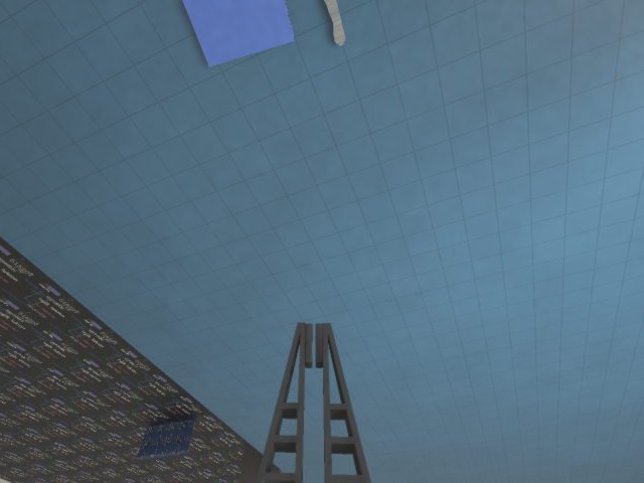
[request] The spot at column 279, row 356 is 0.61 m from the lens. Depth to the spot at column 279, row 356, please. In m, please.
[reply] 0.61 m
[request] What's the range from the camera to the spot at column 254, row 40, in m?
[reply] 0.3 m
